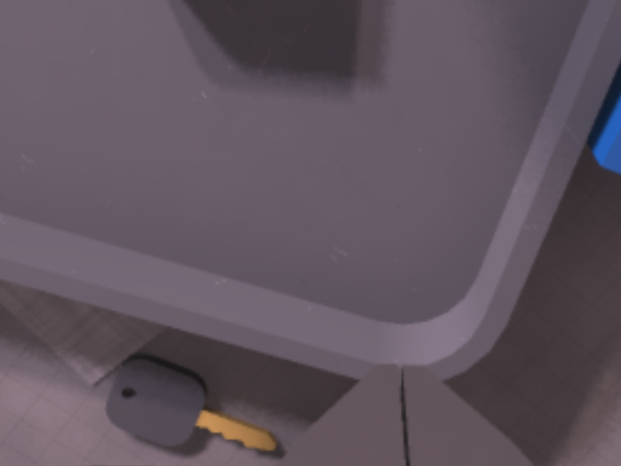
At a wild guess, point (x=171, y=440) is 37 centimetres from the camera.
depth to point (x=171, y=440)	24 centimetres
